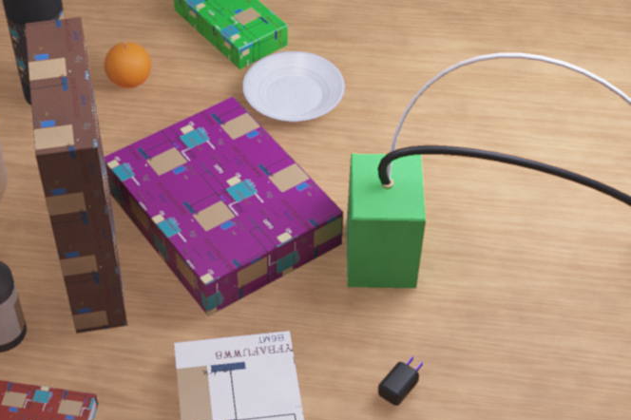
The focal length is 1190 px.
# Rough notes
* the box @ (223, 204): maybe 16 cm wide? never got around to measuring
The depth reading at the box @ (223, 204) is 146 cm.
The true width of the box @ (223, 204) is 21 cm.
